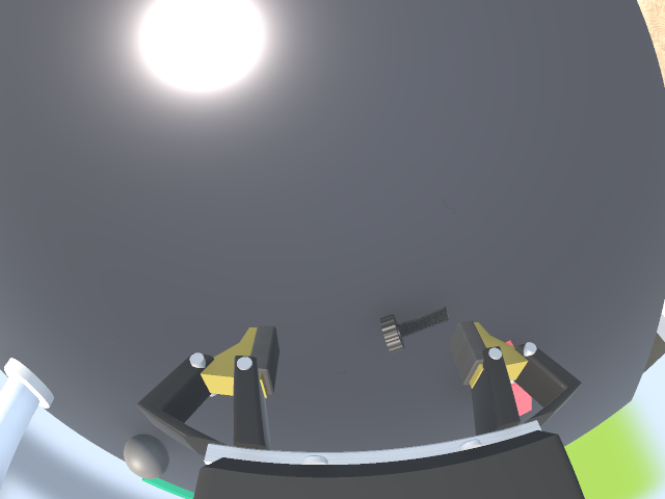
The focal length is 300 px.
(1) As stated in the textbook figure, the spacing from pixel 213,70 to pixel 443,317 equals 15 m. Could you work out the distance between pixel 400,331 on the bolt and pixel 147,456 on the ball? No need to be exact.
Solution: 31 cm.
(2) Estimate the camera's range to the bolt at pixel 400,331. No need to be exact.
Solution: 14 cm.
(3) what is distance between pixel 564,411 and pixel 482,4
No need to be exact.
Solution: 42 cm.
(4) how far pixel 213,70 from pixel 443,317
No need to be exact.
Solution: That 15 m doesn't fit this picture. I'd estimate 15 cm.
